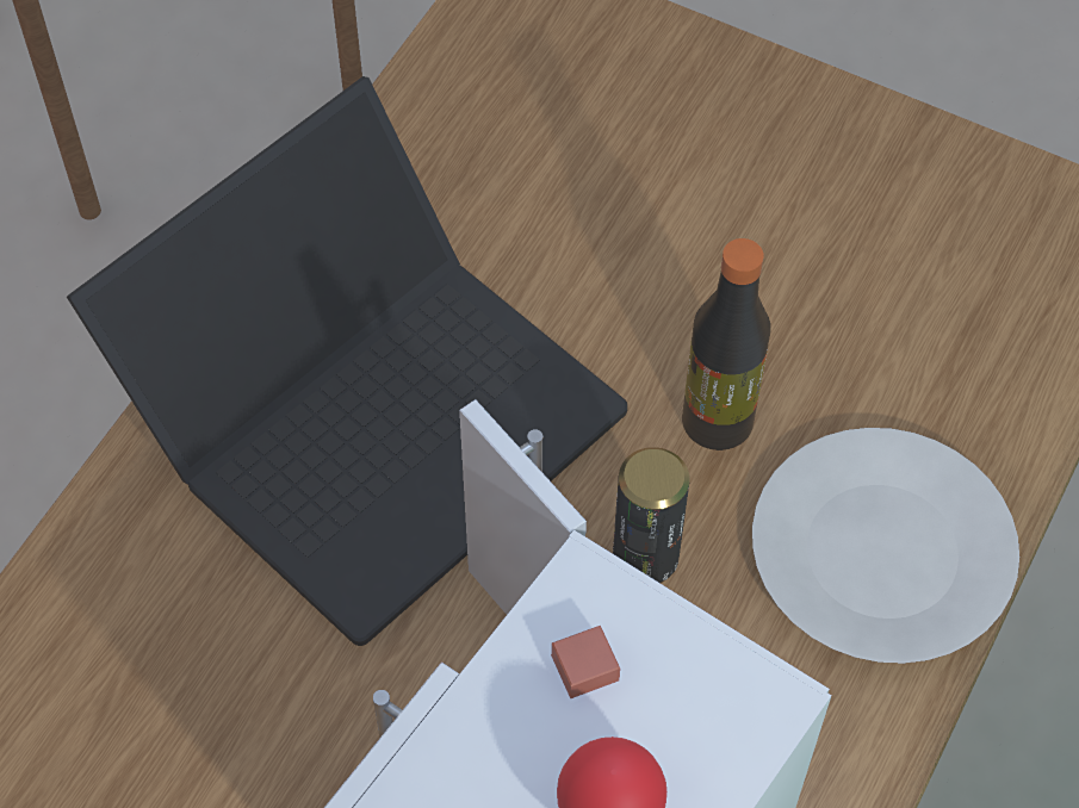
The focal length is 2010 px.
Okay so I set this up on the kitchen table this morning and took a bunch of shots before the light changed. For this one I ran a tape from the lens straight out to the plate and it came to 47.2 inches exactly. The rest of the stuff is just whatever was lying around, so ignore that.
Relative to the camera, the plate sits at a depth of 47.2 inches.
